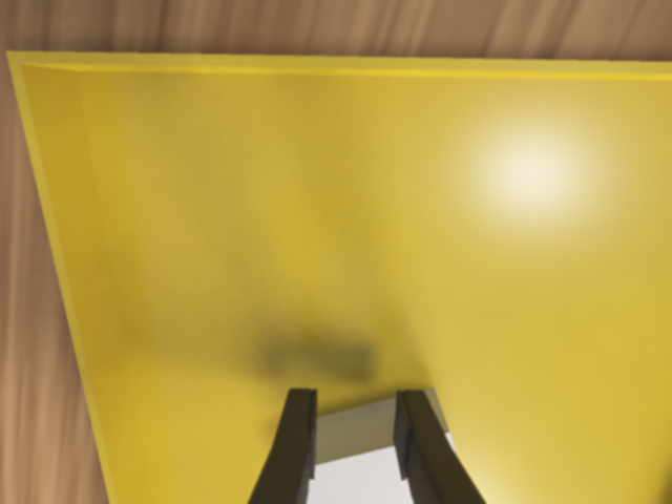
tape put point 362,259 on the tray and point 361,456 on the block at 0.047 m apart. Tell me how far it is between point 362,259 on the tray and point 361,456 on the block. 0.047 m
